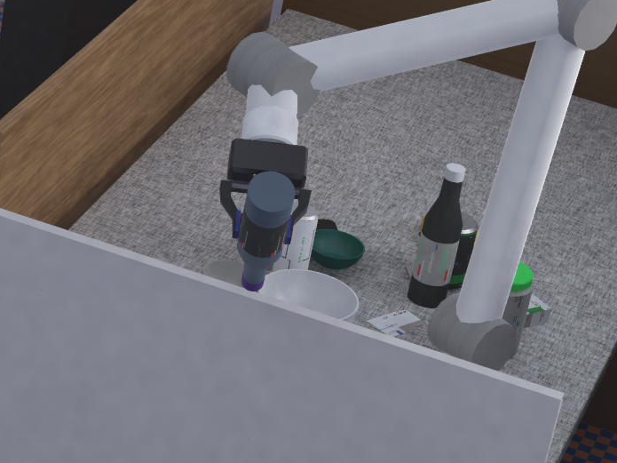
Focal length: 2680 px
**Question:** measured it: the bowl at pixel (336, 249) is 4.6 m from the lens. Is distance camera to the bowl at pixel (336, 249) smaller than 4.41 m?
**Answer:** nope

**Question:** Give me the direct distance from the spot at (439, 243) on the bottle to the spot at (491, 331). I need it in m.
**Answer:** approx. 0.34 m

